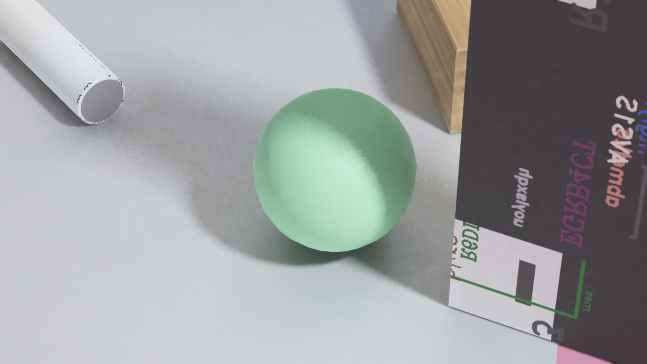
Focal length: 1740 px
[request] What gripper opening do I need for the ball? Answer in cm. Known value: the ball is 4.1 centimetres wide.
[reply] 4.1 centimetres
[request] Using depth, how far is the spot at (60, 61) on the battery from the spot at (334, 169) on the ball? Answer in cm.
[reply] ~10.4 centimetres
